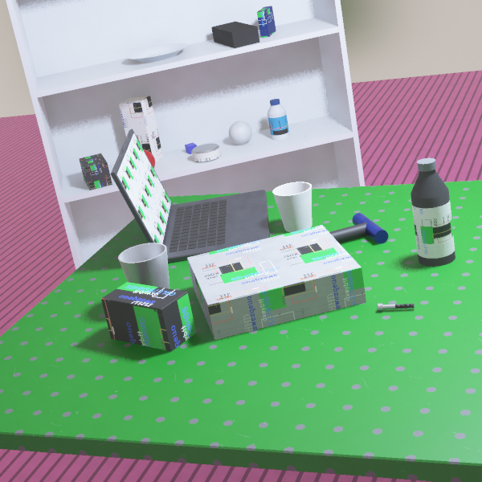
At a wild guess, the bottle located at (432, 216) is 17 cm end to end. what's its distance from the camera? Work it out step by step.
Actual span ≈ 18.2 cm
Edges: (425, 158), (437, 265)
Span in the image = √((437 - 425)² + (265 - 158)²) = 108 px
Focal length ≈ 930 px
Distance = focal length × actual span / span in the image = 930 × 18.2 / 108 = 156.7 cm
